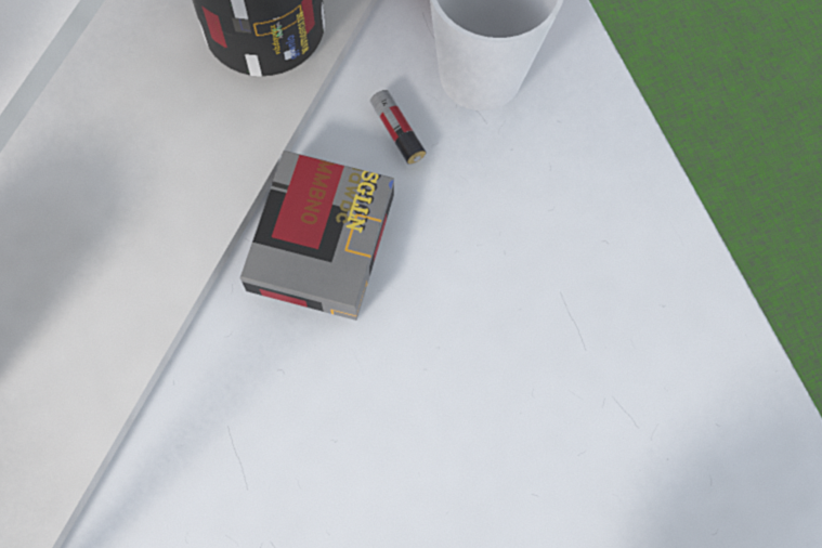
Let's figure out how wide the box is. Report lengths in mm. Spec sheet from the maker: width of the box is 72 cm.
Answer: 72 cm can't be right. It looks like about 72 mm.
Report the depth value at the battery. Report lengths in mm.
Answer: 602 mm
